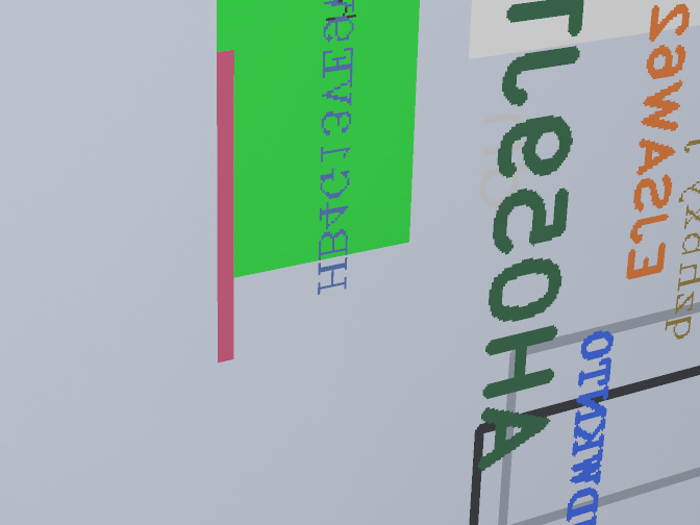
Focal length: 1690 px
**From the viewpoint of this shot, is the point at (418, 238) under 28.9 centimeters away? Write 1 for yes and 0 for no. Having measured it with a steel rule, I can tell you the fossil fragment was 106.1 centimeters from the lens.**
1.

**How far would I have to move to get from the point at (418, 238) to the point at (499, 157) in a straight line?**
1.5 centimeters.

